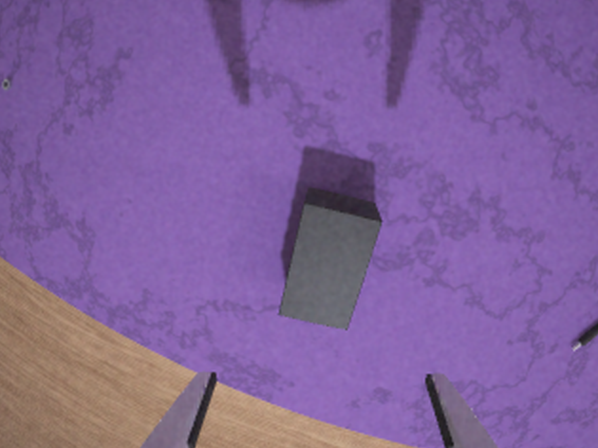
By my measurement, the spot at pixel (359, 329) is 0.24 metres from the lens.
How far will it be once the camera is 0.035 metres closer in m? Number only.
0.205
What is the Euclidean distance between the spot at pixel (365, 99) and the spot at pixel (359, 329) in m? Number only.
0.149
